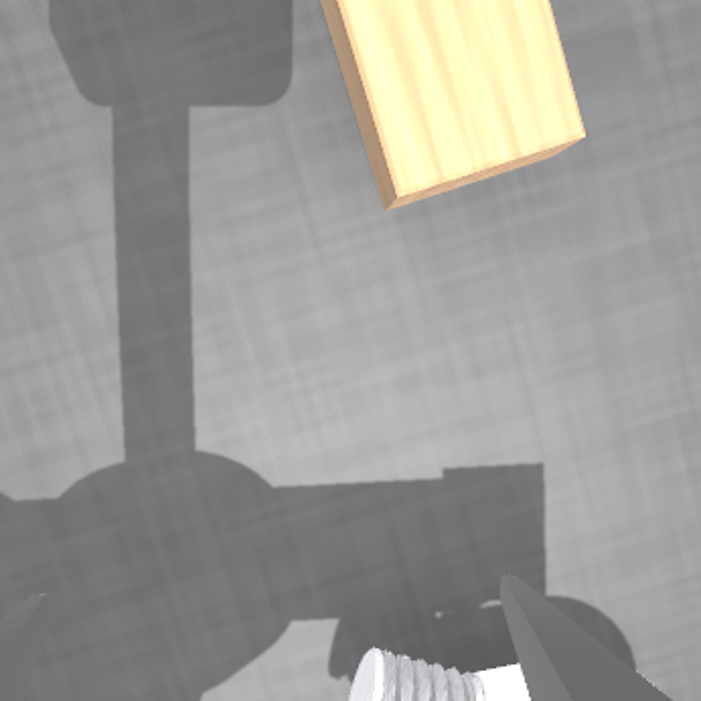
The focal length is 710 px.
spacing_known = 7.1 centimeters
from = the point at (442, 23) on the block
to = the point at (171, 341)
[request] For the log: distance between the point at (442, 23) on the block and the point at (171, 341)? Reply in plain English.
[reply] 7.1 centimeters, going by the figure you gave.
